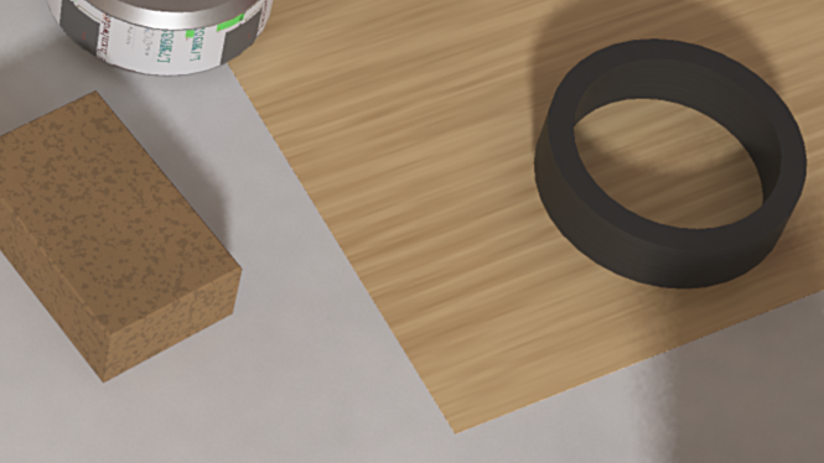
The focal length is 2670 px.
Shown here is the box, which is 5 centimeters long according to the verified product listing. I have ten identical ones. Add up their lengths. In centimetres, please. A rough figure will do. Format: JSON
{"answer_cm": 50}
